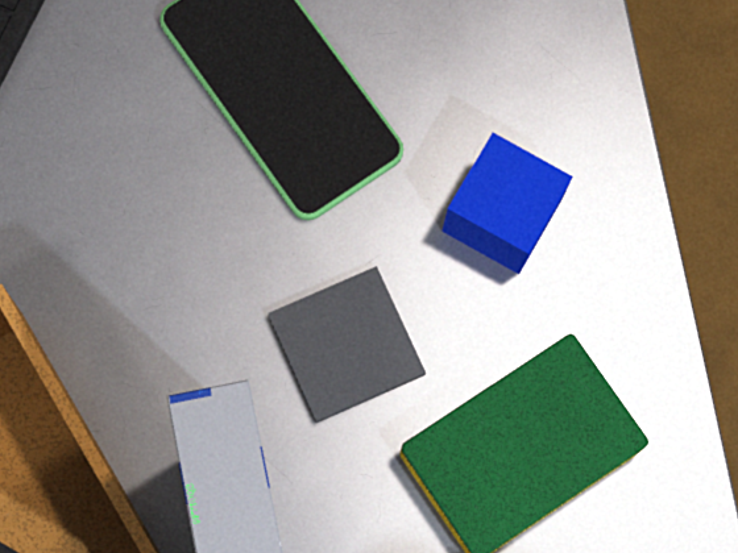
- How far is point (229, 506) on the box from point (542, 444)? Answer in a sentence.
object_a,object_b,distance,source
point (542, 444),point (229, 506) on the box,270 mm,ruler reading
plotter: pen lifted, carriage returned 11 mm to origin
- Measured in 3D, the distance from point (229, 506) on the box to point (542, 444) is 270 mm.
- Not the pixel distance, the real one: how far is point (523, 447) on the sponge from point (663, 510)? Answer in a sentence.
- Between point (523, 447) on the sponge and point (663, 510), the distance is 102 mm.
